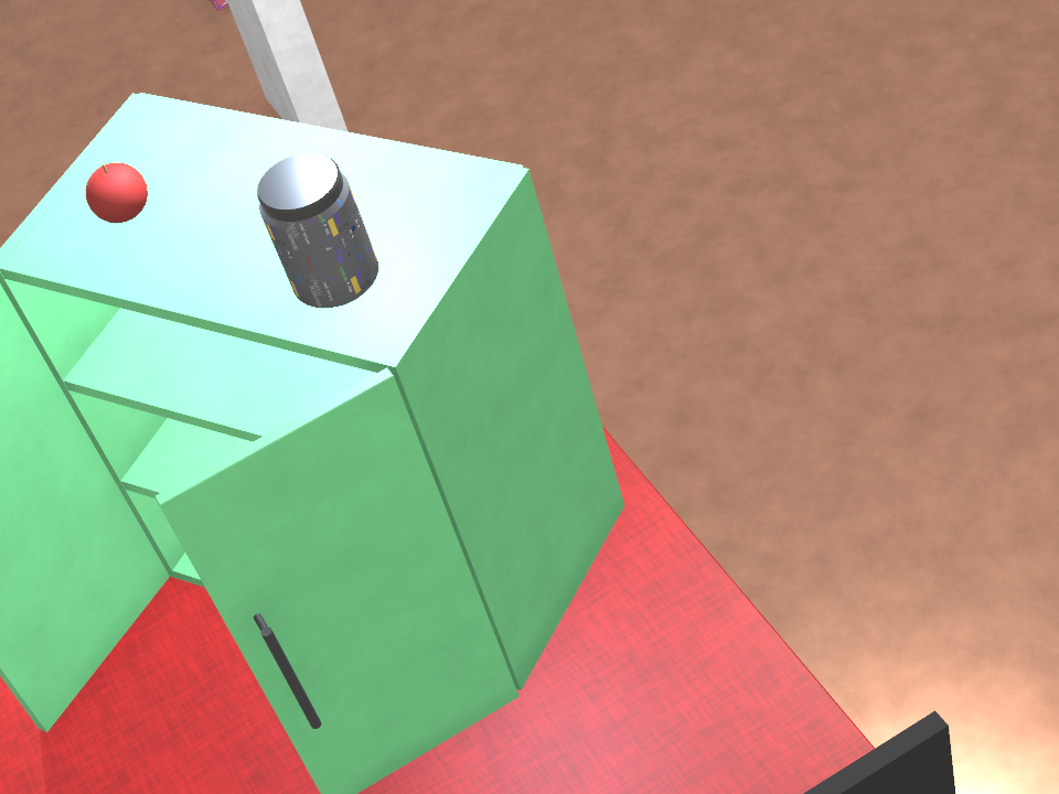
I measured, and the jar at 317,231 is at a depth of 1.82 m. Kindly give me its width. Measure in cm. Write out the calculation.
Distance from the camera = 182.0 cm, as given
Endpoints: (275, 247), (359, 213)
Size in the image = sqrt((359 - 275)**2 + (247 - 213)**2) = 91 px
Focal length ~ 2000 px
Actual size = distance from the camera * size in the image / focal length = 182.0 * 91 / 2000 = 8.3 cm
